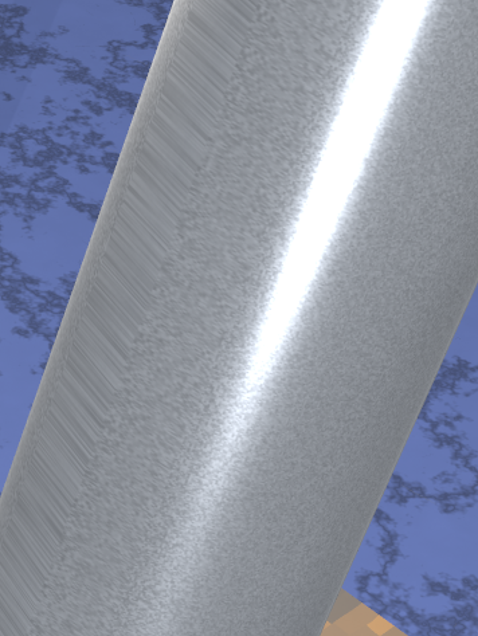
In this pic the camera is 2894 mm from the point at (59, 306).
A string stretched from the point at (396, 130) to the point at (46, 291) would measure 2517 mm.
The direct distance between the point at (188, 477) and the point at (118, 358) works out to 28 mm.
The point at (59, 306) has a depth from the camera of 2894 mm.
